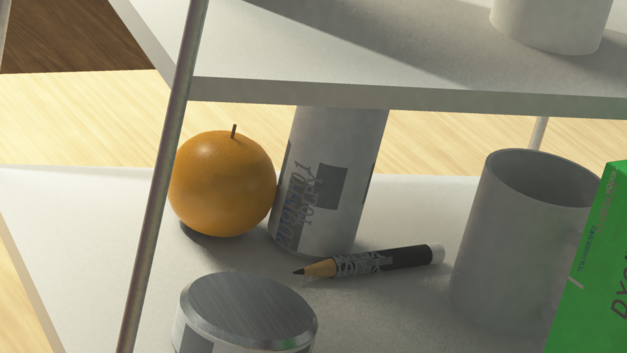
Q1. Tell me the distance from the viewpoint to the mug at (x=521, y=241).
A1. 1142 mm.

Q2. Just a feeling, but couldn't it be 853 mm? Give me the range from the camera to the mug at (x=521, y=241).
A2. 1142 mm.

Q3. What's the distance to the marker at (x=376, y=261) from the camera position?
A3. 1197 mm.

